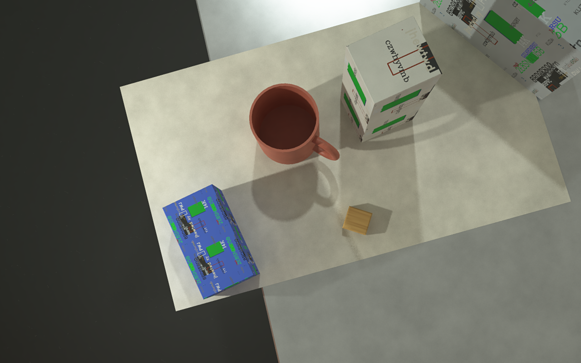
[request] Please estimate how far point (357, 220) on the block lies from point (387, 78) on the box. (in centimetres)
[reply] 24.8 cm
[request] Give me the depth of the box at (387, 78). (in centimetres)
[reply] 66.6 cm
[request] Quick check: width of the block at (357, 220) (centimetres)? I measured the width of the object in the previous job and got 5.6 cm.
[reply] 3.1 cm
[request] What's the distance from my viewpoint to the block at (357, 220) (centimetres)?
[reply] 86 cm
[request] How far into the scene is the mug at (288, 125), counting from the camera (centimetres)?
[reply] 89 cm
